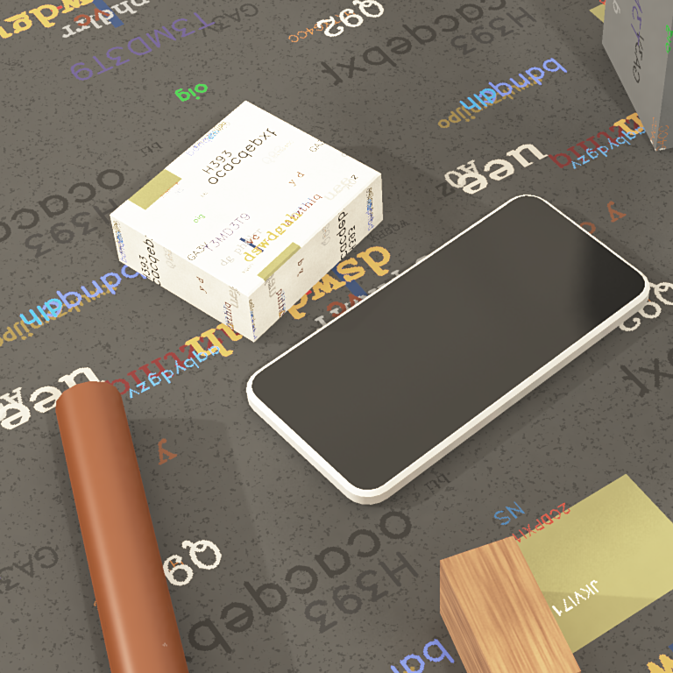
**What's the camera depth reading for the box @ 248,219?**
72cm

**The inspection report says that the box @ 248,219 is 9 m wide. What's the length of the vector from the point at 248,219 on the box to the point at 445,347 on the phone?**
10cm

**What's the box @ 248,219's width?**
Roughly 9cm. The 9 m figure must have the wrong number or unit.

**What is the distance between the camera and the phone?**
70cm

